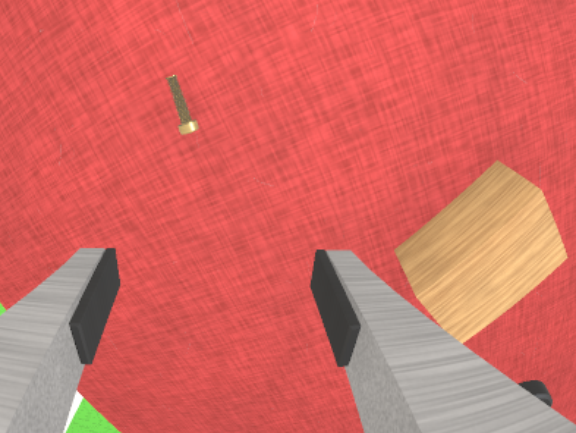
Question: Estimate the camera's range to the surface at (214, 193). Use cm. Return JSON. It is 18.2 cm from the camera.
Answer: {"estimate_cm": 18.2}

